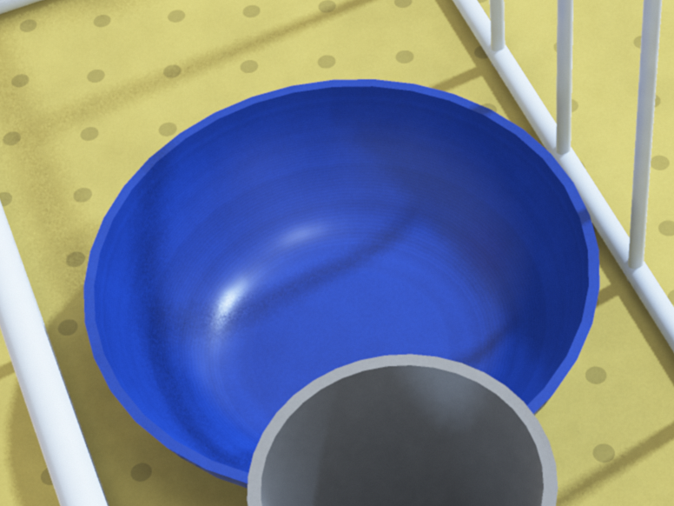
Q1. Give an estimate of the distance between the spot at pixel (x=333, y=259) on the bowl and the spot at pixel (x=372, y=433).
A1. About 146 mm.

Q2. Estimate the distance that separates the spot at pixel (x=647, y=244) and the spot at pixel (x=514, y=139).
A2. About 59 mm.

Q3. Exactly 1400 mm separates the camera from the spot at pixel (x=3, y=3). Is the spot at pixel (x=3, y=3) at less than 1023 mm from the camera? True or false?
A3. False.

